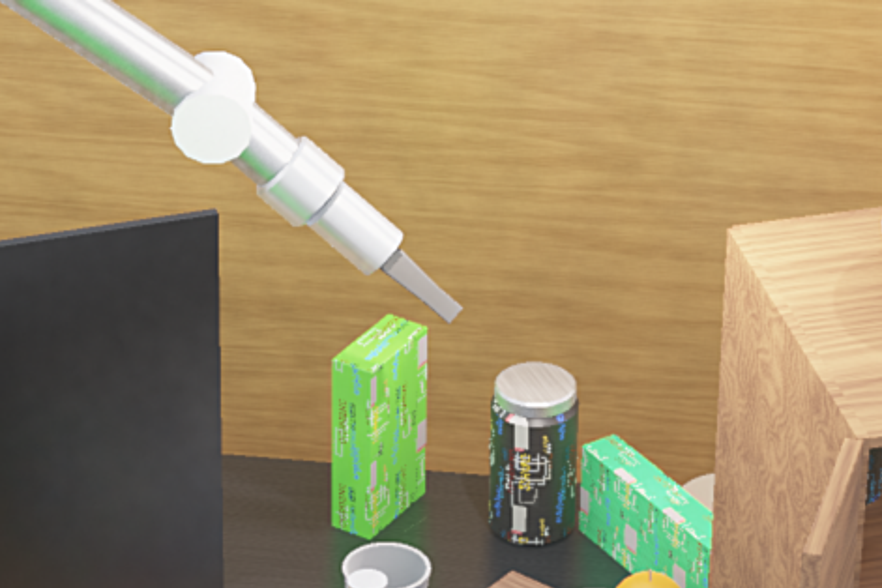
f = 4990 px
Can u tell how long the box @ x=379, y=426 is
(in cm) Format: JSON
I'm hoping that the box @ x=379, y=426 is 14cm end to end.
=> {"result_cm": 18}
